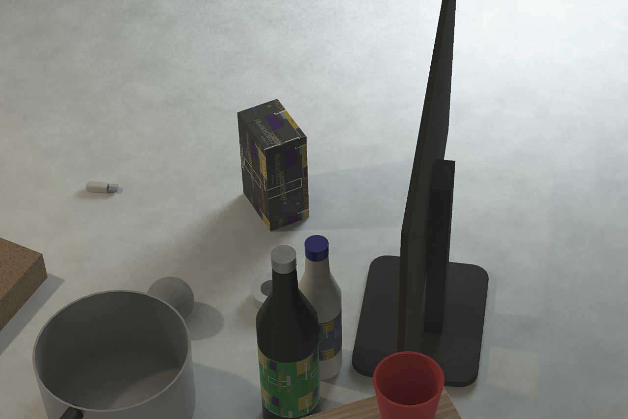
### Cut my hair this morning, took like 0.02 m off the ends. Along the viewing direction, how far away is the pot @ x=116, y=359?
1.94 m

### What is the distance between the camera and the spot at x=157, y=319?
1.89 m

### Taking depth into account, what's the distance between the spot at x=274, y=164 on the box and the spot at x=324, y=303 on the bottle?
0.29 m

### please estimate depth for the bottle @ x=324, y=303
1.81 m

